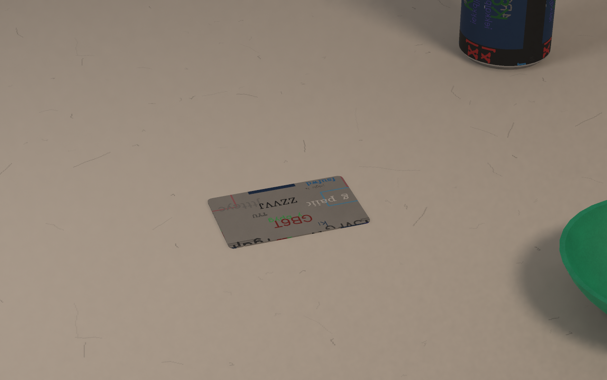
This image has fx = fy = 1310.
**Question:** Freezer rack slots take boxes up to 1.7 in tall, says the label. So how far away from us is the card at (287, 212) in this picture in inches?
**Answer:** 30.5 in.

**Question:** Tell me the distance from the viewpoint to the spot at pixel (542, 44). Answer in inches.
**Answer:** 36.4 in.

